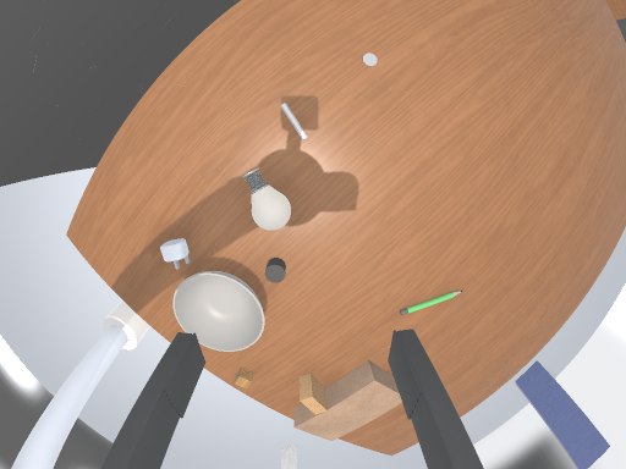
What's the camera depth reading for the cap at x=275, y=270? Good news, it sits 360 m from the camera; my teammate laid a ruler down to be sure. 360 m can't be right. It looks like about 356 millimetres.
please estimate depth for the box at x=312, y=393 Roughly 404 millimetres.
